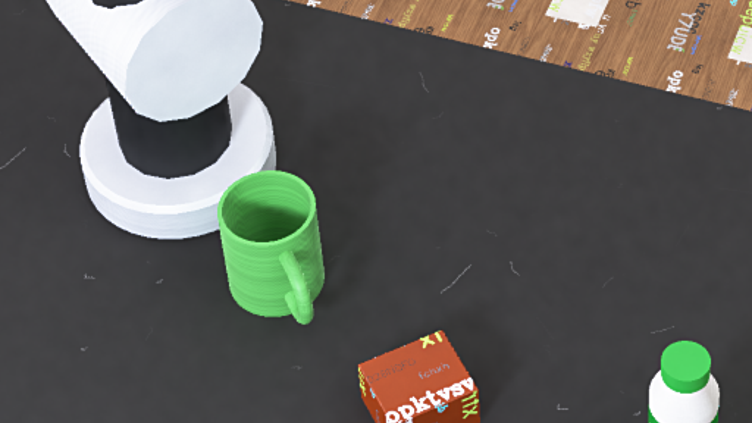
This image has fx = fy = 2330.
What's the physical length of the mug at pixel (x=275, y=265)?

10 centimeters

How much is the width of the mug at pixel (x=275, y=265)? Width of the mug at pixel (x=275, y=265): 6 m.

I think there's been a mix-up: it looks like 6 centimeters, not 6 m.

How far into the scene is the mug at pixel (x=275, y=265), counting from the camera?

154 centimeters

